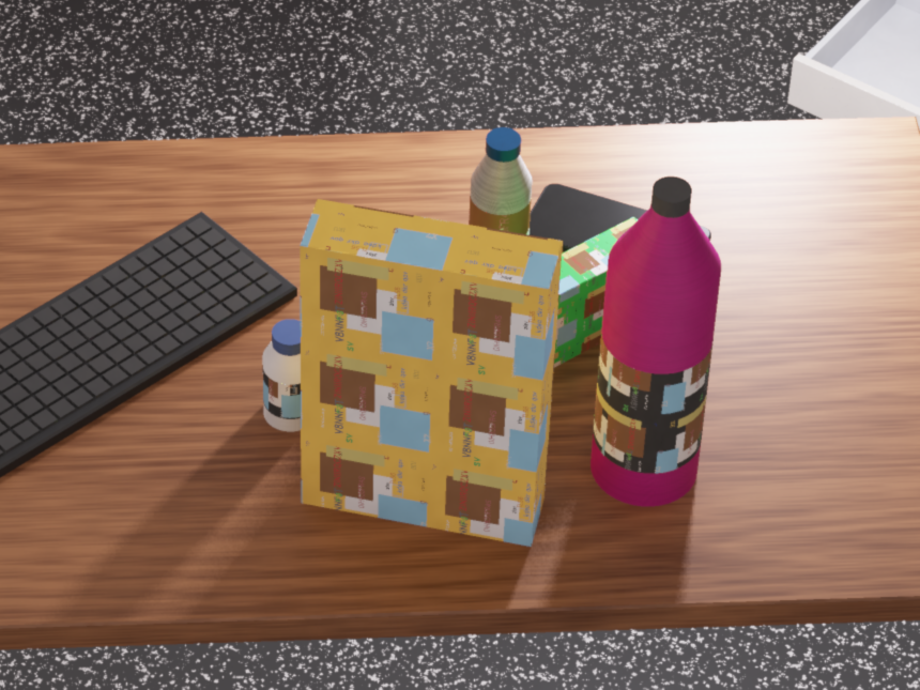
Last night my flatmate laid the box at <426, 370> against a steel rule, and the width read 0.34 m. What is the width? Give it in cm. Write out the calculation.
True span ~ 34.0 cm (from the question)
There's nothing to calculate: the width is 34.0 cm.
